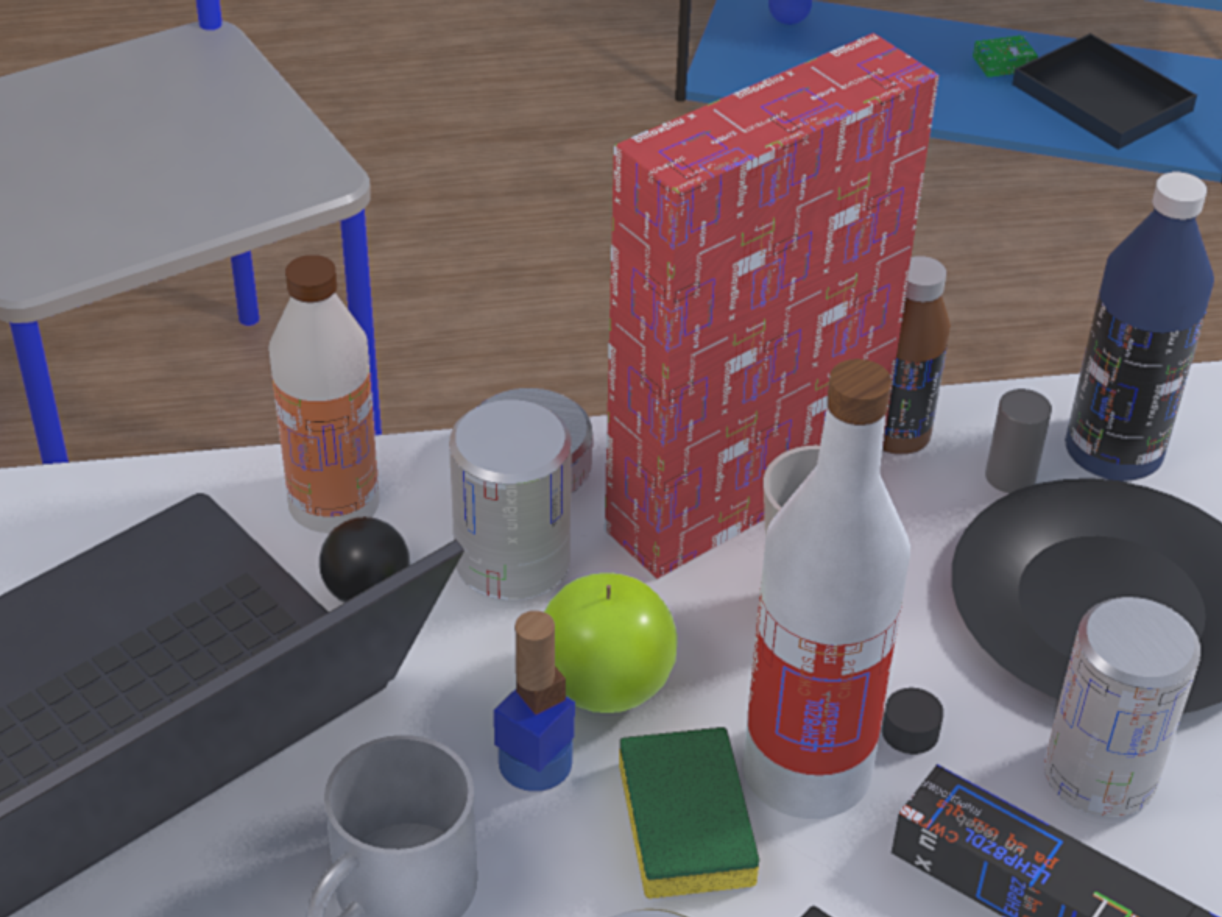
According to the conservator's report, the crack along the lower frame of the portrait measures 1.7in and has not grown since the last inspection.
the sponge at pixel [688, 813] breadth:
2.6in
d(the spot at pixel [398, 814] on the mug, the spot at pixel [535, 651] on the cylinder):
5.1in
